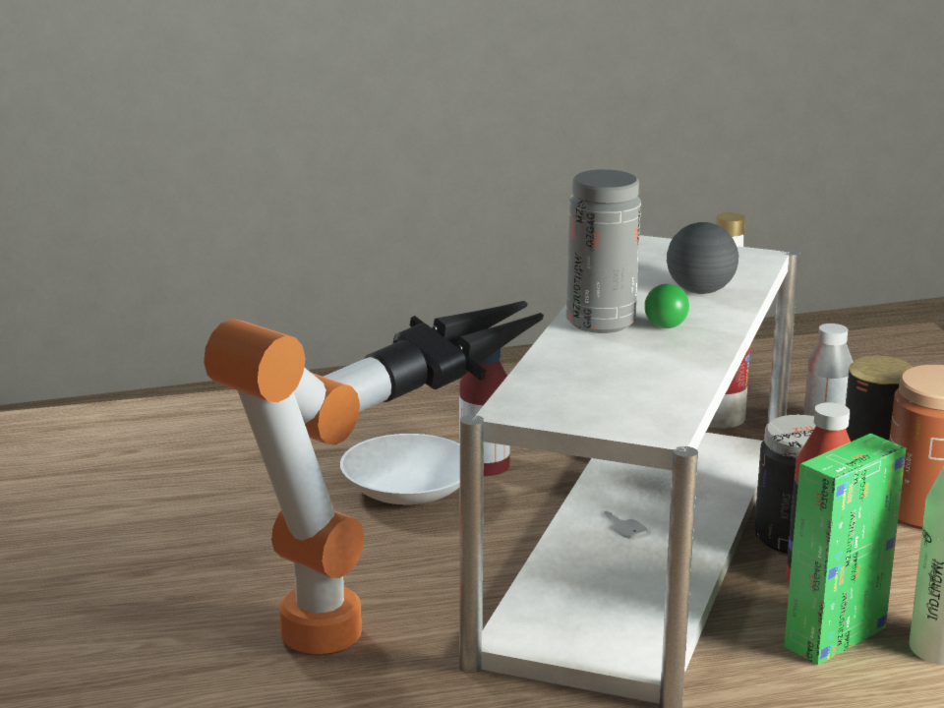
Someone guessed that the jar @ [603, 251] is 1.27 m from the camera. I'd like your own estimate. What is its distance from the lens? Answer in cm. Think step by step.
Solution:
True size ~ 14.2 cm
Edge pixels: (599, 333), (606, 169)
Size in the image = sqrt((606 - 599)**2 + (333 - 169)**2) = 164 px
Focal length ~ 1750 px
Depth = focal length * true size / size in the image = 1750 * 14.2 / 164 = 151.5 cm
